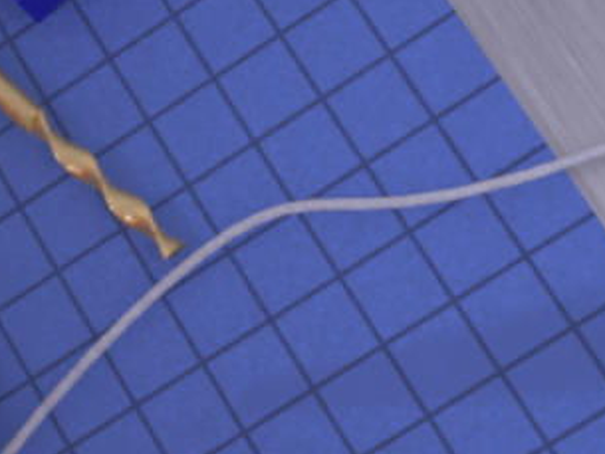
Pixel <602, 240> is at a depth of 20.8 centimetres.
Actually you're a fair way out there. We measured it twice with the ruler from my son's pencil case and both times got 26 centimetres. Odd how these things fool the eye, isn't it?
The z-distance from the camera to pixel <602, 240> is 26 centimetres.
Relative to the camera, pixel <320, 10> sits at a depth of 28.7 centimetres.
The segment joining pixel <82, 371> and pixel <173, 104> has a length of 10.2 centimetres.
